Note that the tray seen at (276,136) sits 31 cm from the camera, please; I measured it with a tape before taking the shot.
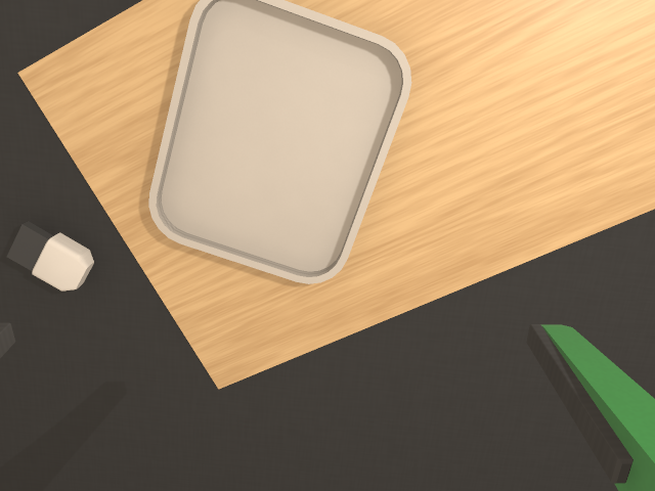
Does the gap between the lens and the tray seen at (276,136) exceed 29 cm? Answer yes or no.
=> yes
